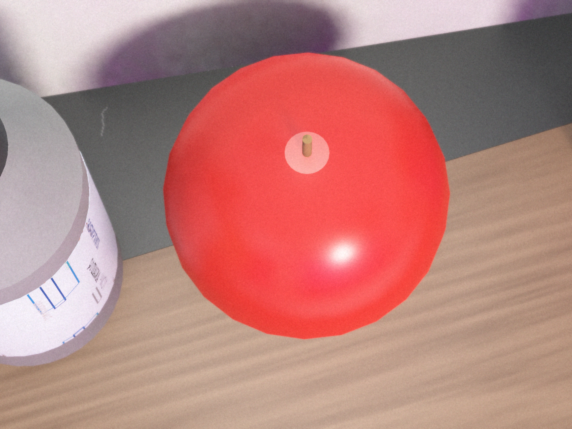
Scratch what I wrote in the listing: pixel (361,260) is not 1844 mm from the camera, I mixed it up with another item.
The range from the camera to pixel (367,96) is 380 mm.
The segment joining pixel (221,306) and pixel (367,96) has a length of 70 mm.
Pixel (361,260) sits 371 mm from the camera.
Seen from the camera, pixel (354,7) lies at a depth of 428 mm.
